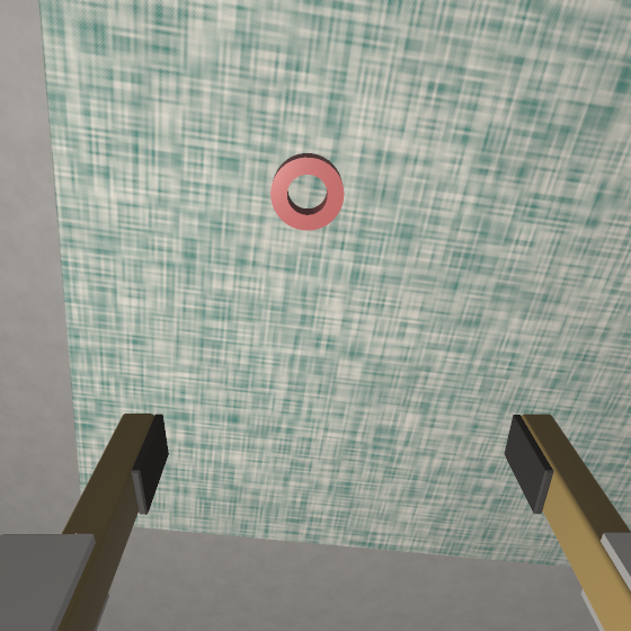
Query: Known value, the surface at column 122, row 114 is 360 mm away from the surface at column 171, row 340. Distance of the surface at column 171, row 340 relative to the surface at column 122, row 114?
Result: 360 mm
